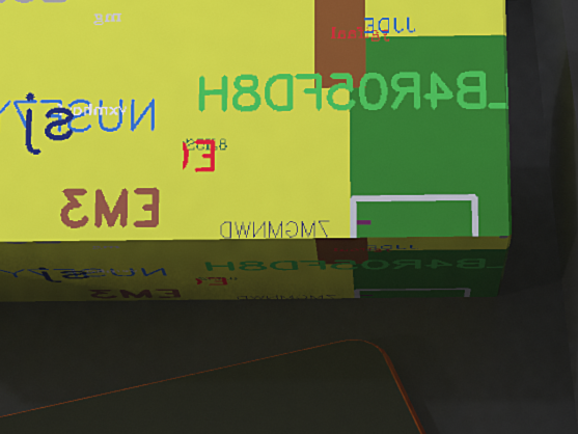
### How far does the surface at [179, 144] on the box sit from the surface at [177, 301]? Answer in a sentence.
From the surface at [179, 144] on the box to the surface at [177, 301] it is 76 millimetres.

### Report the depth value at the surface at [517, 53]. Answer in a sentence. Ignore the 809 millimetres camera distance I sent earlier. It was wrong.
Measured from the camera, the surface at [517, 53] is 763 millimetres away.

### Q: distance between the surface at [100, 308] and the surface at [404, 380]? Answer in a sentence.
The surface at [100, 308] and the surface at [404, 380] are 97 millimetres apart.

